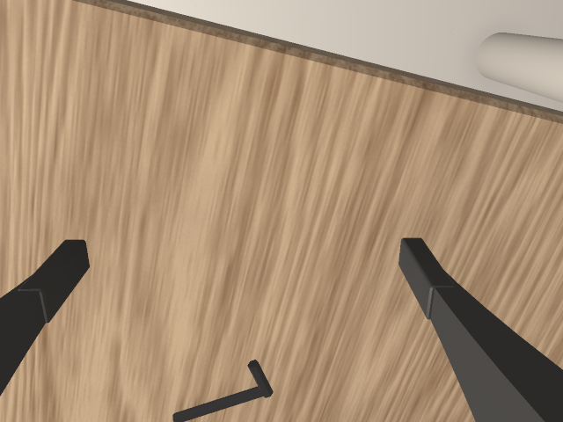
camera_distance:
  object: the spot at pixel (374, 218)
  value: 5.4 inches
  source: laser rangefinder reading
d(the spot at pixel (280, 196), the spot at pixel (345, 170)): 0.8 inches
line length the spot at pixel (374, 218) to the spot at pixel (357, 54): 30 inches
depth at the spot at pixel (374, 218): 5.4 inches
